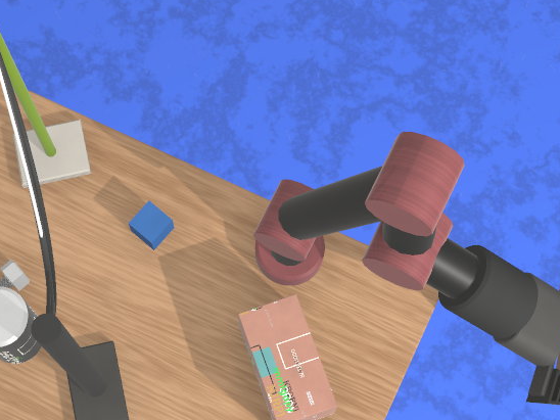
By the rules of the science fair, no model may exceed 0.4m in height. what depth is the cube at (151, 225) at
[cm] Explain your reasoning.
True span ~ 4.1 cm
Edges: (138, 213), (165, 237)
Span in the image = sqrt((165 - 138)**2 + (237 - 213)**2) = 36 px
Focal length ~ 1310 px
Distance from the camera = focal length * true span / span in the image = 1310 * 4.1 / 36 = 149.2 cm
